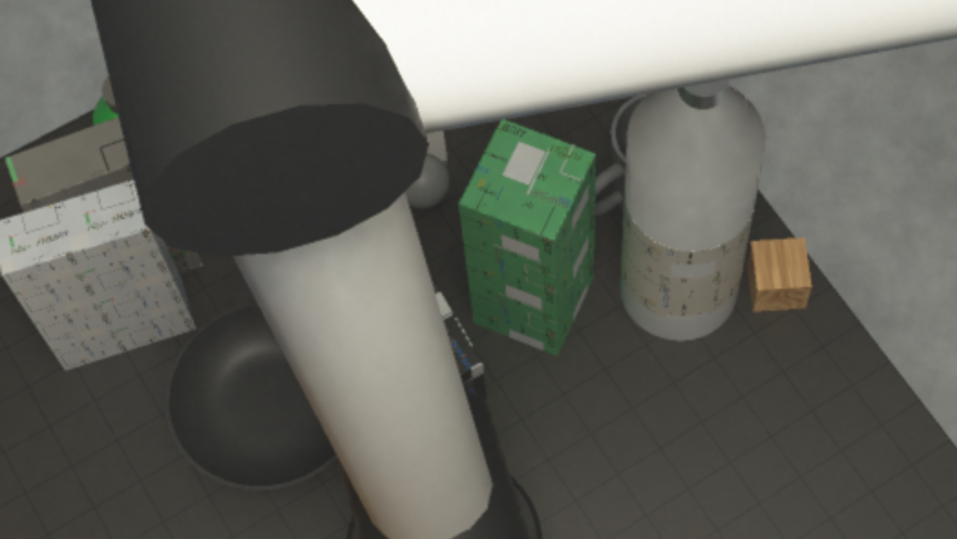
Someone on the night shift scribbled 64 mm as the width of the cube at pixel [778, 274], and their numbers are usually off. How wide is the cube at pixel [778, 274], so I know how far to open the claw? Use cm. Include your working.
Depth: about 137.2 cm
Opposite edges: (750, 276), (808, 272)
Span in pixels = sqrt((808 - 750)^2 + (276 - 272)^2) = 58 px
Focal length: about 1890 px
Real span = depth * span in pixels / focal length = 137.2 * 58 / 1890 = 4.2 cm
